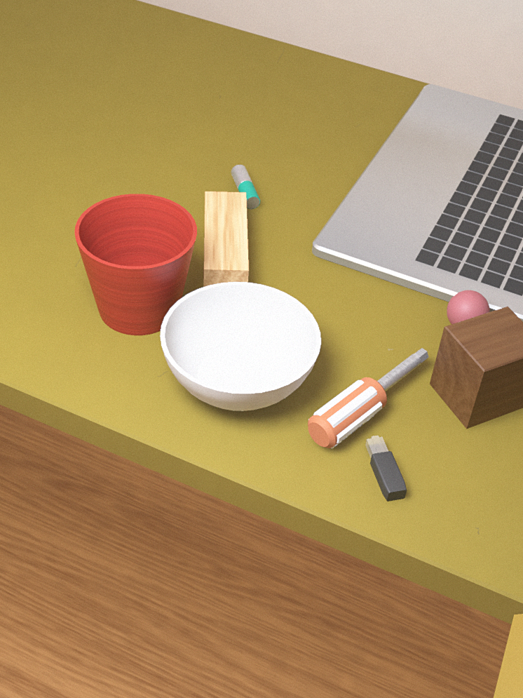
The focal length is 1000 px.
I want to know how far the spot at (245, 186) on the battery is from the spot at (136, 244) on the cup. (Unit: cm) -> 14.8
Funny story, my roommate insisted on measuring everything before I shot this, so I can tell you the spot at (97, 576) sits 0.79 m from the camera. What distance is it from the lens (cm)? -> 79
